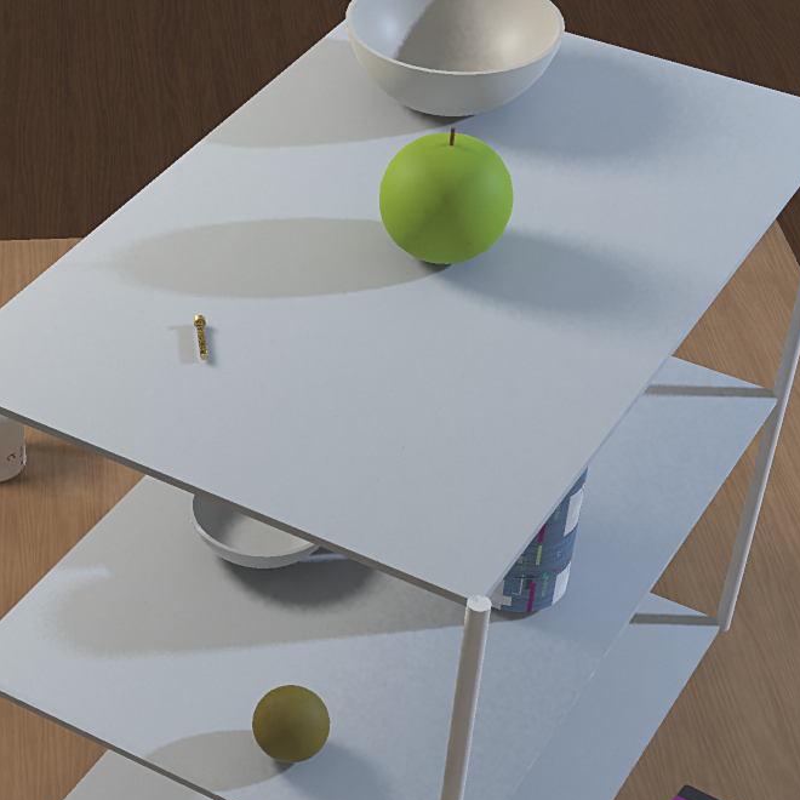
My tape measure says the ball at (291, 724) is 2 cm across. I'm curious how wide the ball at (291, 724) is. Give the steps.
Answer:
Real size = 2.0 cm (as stated)
There's nothing to calculate: the width is 2.0 cm.
